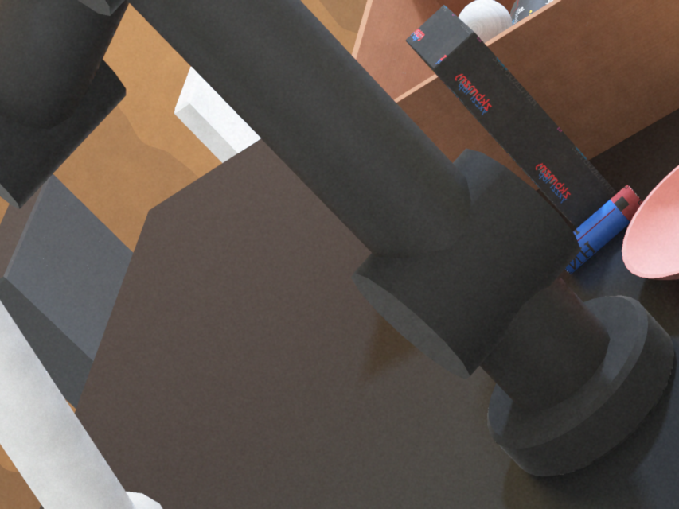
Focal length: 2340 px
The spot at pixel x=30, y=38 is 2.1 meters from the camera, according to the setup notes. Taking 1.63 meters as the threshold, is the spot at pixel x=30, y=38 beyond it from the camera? Yes.
